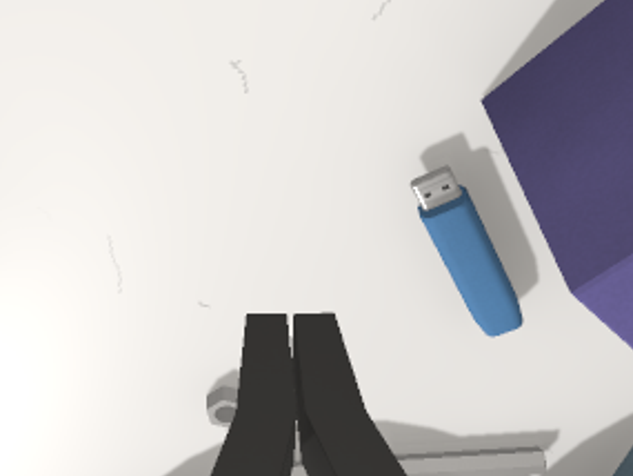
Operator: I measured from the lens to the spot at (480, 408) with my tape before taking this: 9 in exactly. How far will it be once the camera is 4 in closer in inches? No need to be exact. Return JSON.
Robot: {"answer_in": 5}
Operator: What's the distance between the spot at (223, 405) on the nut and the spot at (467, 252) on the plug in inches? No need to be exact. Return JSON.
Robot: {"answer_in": 3}
